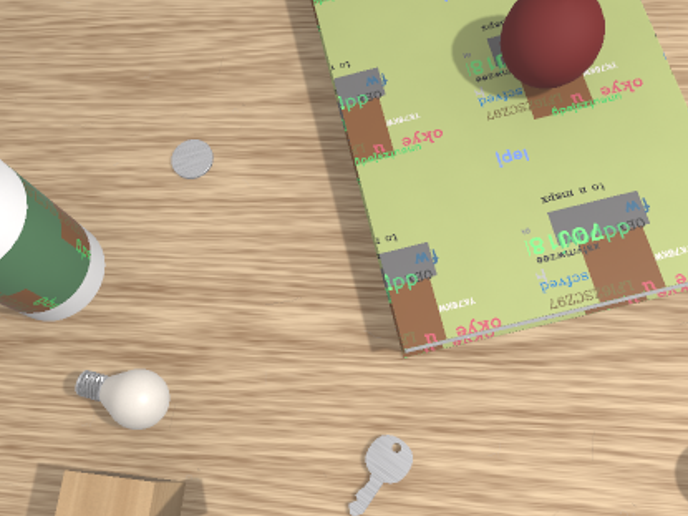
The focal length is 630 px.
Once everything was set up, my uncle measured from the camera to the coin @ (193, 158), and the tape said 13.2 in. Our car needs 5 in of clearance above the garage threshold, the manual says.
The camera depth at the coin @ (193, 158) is 13.2 in.
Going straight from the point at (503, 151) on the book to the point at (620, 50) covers 3 in.
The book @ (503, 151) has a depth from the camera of 11.8 in.
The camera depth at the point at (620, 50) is 12.4 in.
